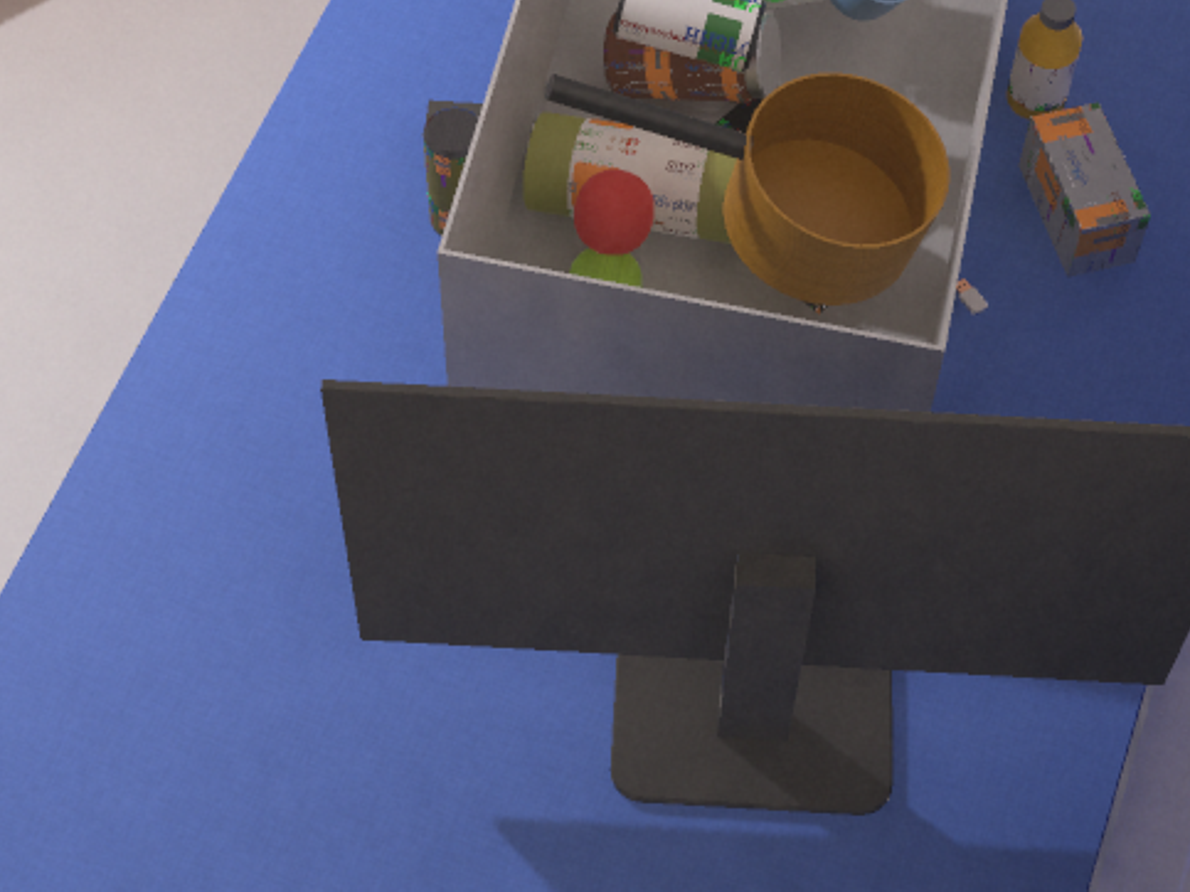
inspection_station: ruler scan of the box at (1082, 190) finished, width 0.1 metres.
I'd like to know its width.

0.1 metres

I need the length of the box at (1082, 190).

About 0.16 metres

